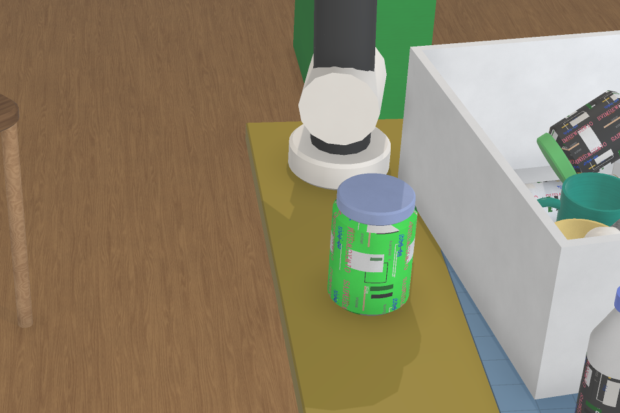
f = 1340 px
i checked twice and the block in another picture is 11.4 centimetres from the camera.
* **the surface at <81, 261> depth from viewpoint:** 269.9 centimetres.
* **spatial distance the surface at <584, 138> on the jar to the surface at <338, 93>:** 27.3 centimetres.
